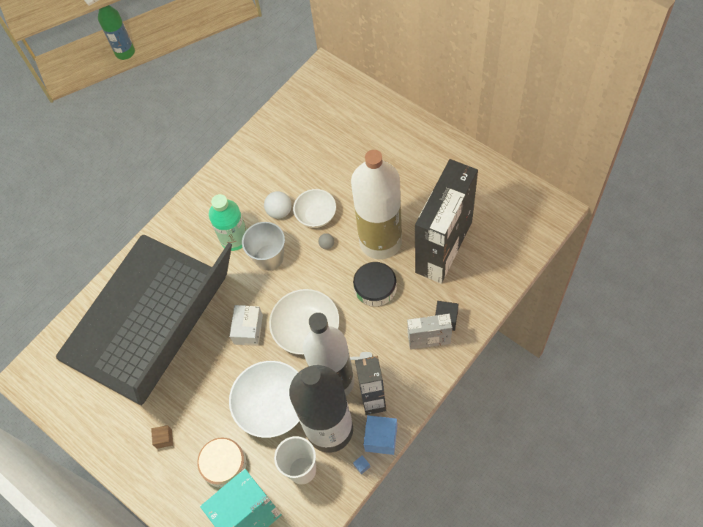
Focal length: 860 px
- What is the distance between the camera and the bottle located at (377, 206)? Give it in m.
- 1.55 m
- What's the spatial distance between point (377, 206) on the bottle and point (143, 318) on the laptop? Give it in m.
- 0.53 m
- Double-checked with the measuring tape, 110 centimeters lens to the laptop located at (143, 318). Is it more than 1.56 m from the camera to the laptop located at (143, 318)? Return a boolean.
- False
